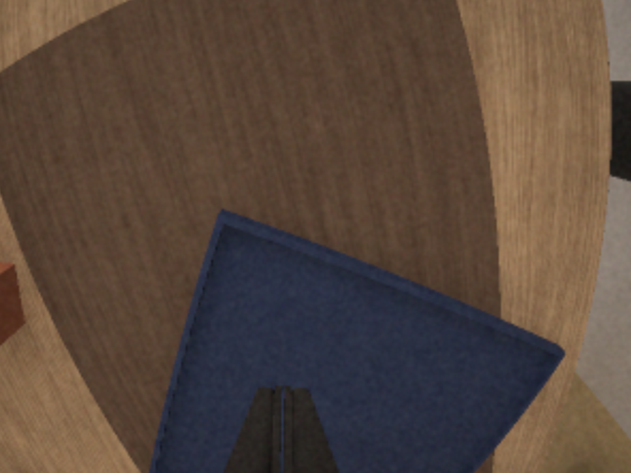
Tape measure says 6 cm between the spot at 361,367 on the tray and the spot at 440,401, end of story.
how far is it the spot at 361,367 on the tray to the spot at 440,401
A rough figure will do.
6 cm
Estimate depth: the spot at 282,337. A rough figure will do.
22 cm
